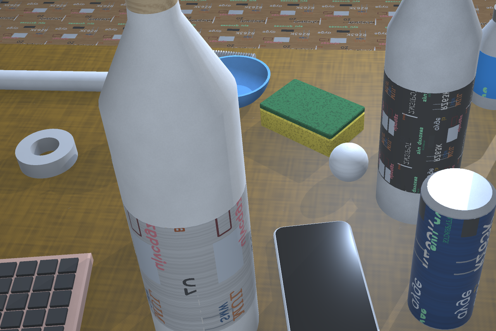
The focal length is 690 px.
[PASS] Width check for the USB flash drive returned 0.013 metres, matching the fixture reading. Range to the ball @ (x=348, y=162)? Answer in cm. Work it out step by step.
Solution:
Actual size ≈ 3.9 cm
Edge pixels: (329, 162), (368, 162)
Apparent size = 368 - 329 = 39 px
Depth = focal length * actual size / apparent size = 690 * 3.9 / 39 = 69.0 cm
